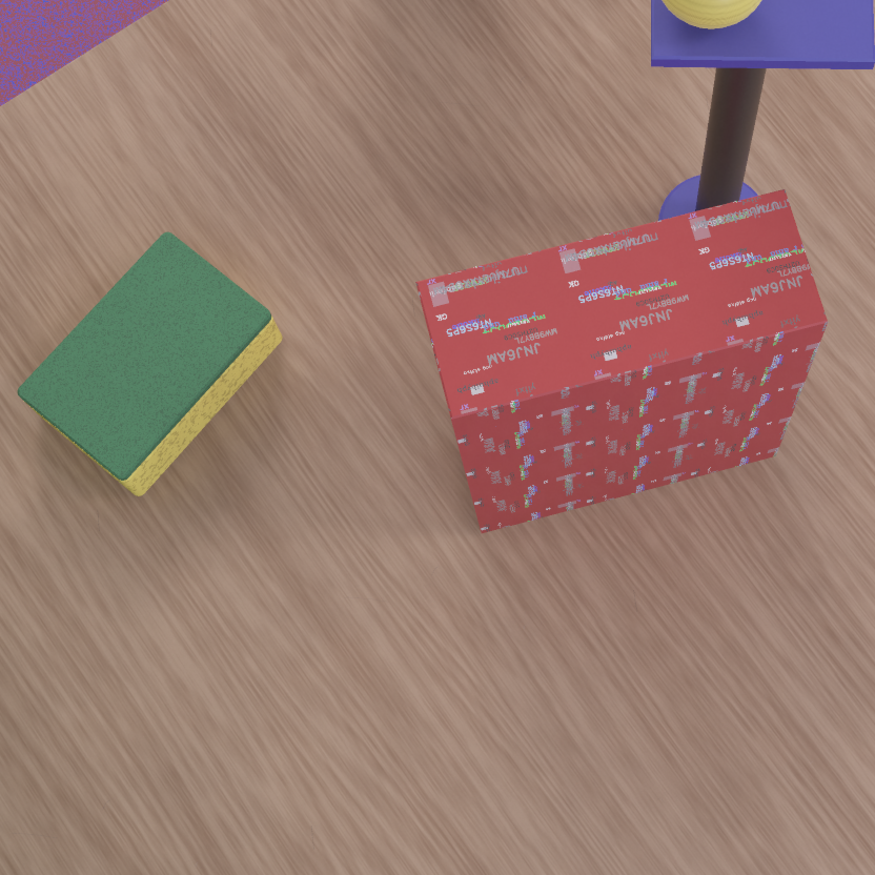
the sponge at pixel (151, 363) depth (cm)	88
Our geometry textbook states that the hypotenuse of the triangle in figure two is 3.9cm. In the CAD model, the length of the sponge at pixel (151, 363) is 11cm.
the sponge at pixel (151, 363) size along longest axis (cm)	11
